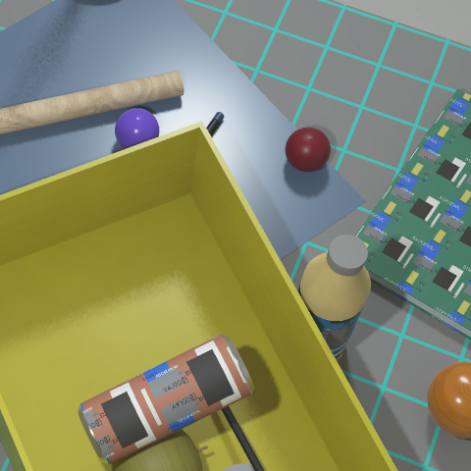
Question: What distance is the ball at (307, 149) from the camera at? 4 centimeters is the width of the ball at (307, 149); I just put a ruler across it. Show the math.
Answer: Physical size = 4.0 cm (as stated)
Endpoints: (285, 149), (330, 149)
Size in pixels = 330 - 285 = 45 px
Focal length ≈ 1320 px
Distance = focal length * physical size / size in pixels = 1320 * 4.0 / 45 = 117.3 cm
